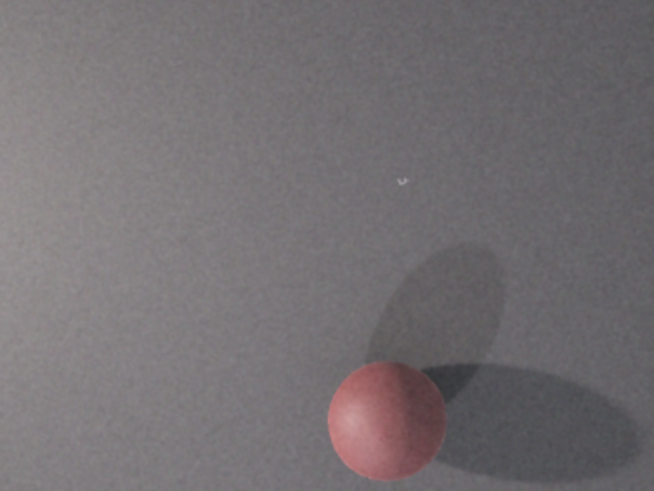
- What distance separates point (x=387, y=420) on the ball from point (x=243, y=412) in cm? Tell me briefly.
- Just about 6.9 cm.
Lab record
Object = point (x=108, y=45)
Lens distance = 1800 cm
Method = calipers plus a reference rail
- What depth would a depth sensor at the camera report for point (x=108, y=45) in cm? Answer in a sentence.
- About 26.7 cm, going by the photo. Is 1800 cm a typo?
